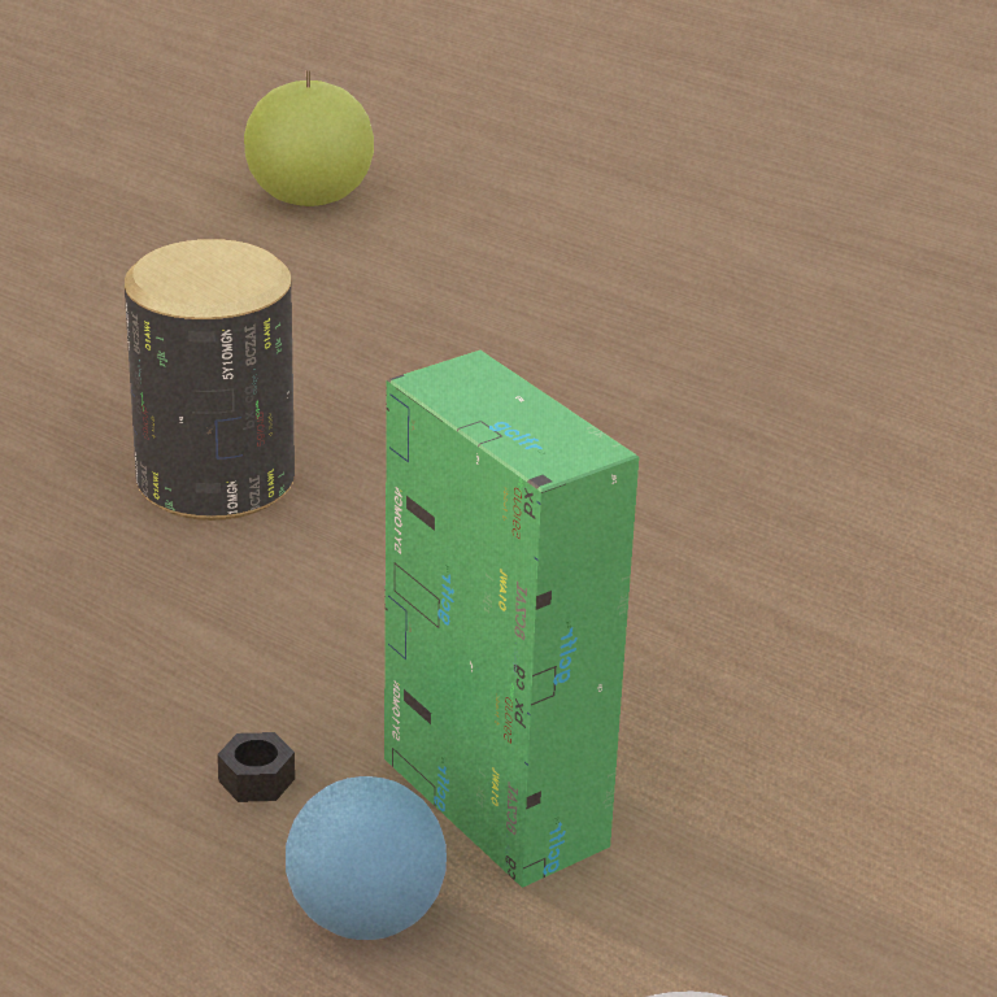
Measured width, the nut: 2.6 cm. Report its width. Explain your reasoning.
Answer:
True size ≈ 2.6 cm (from the question)
Answer: 2.6 cm
